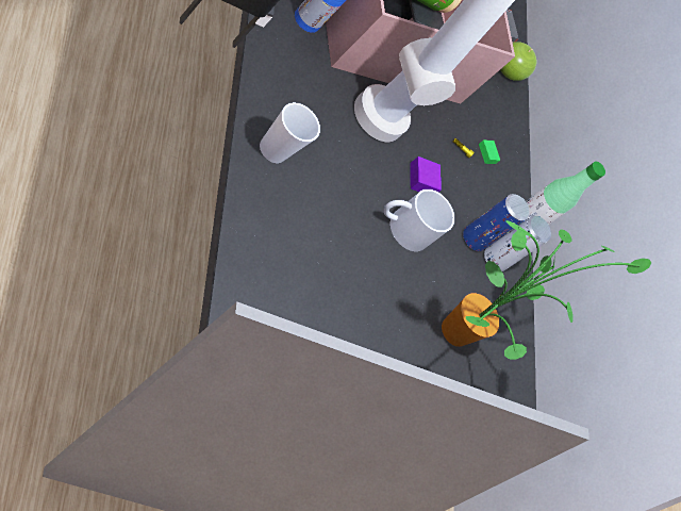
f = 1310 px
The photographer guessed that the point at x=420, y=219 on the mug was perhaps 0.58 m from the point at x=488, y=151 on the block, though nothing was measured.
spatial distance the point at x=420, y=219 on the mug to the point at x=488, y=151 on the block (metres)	0.34
